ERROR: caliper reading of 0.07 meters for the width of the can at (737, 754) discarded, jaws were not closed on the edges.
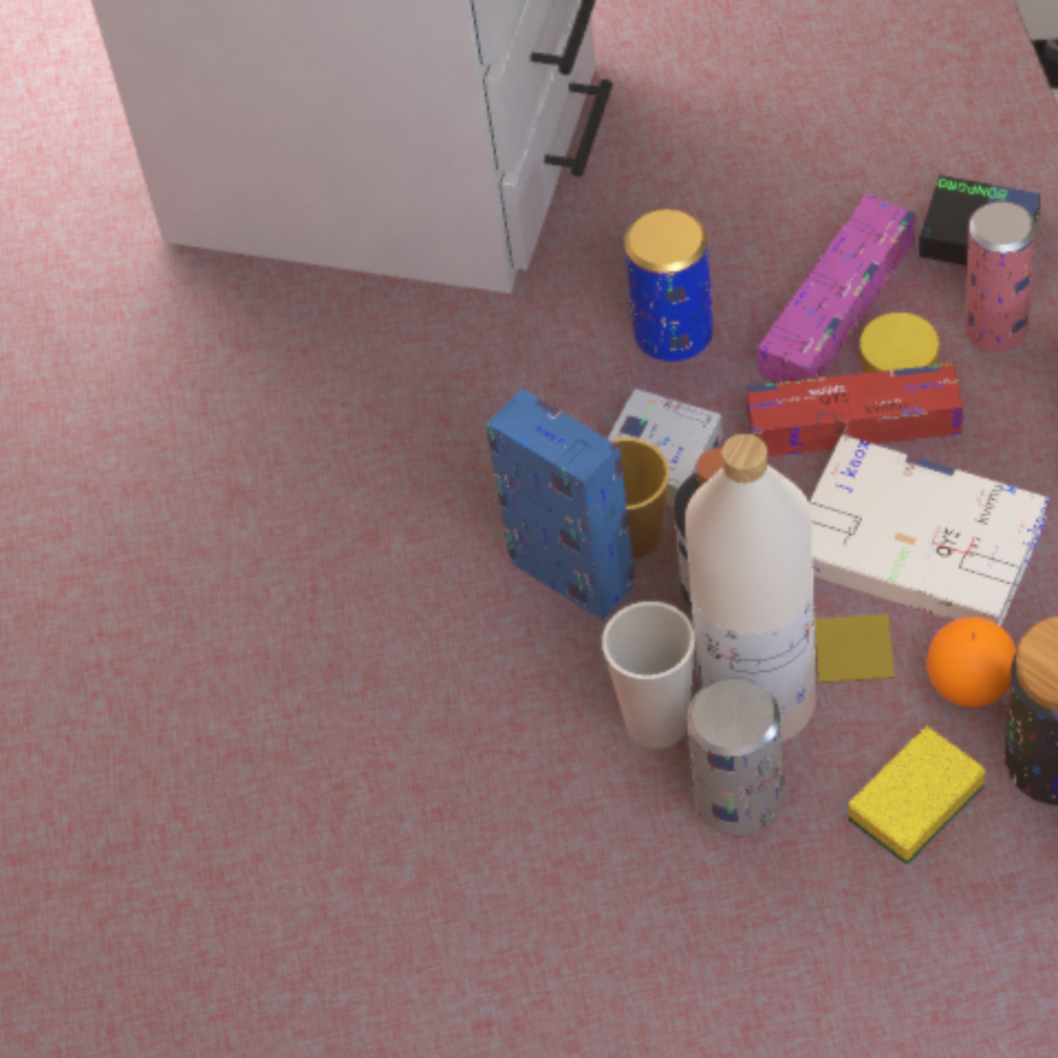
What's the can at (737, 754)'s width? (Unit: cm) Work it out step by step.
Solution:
Distance ≈ 204.2 cm
Endpoints: (691, 758), (782, 754)
Size in the image = √((782 - 691)² + (758 - 754)²) = 91 px
Focal length ≈ 2880 px
Physical size = distance · size in the image / focal length = 204.2 · 91 / 2880 = 6.5 cm
